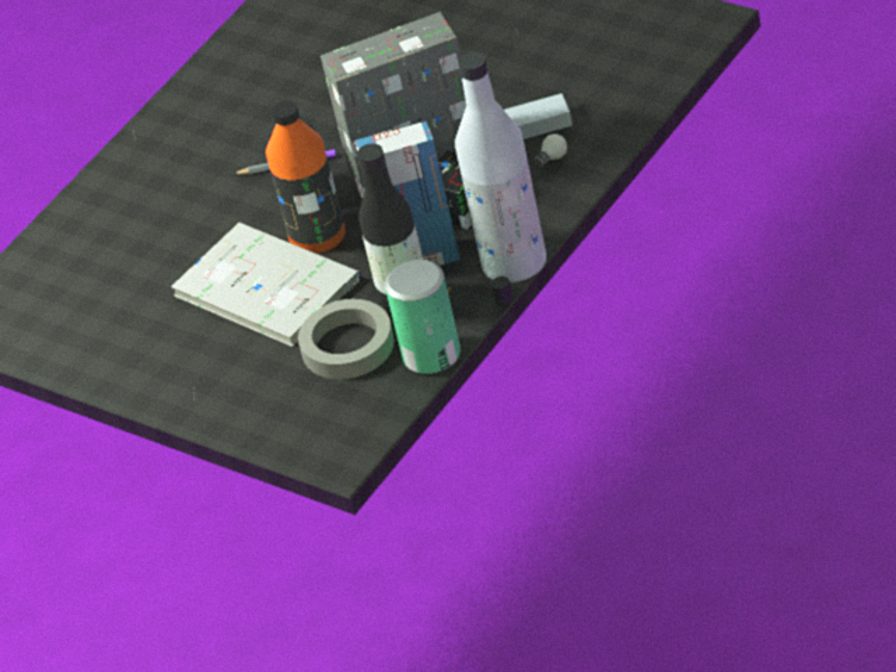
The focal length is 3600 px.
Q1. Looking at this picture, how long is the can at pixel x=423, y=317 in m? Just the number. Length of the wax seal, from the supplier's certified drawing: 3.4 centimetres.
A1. 0.13

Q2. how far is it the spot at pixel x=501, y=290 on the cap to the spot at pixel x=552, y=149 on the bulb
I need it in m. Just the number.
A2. 0.25

